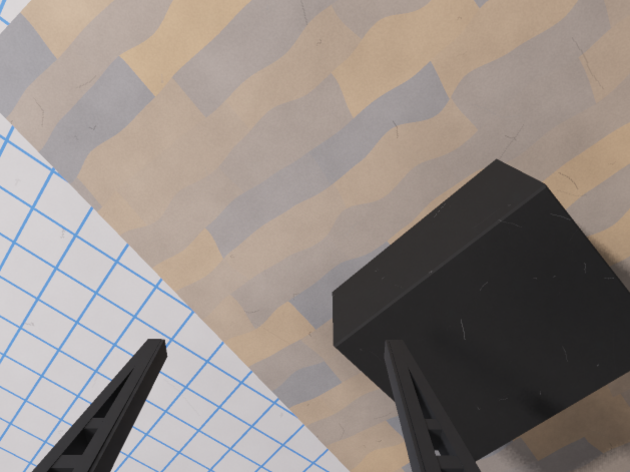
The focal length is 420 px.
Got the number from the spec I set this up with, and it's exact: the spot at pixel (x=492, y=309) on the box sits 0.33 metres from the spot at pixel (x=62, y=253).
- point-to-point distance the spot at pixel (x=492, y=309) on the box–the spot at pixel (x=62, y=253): 0.33 metres
